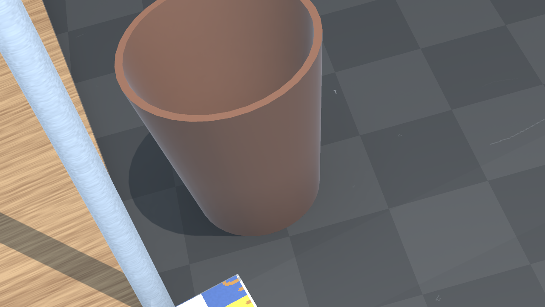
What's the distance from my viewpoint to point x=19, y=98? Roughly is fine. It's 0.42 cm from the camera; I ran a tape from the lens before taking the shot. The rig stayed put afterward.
Roughly 0.42 m. The 0.42 cm figure must have the wrong number or unit.
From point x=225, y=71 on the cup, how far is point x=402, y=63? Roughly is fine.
approx 0.09 m
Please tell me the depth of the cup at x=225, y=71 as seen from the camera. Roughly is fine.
Maybe 0.36 m.
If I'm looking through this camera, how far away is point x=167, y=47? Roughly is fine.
Maybe 0.34 m.
